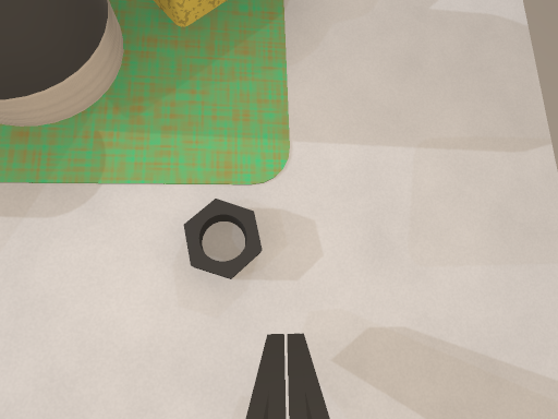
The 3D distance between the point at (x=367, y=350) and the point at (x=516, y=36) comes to 5 in.
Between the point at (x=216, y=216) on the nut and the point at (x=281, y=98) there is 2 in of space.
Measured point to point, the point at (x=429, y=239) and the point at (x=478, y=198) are 1 in apart.
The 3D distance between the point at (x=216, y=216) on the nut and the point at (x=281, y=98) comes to 2 in.
